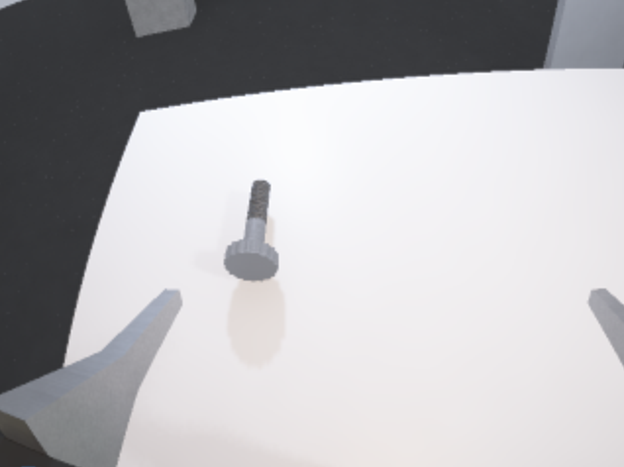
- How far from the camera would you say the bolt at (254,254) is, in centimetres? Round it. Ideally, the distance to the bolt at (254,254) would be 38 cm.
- Roughly 28 cm.
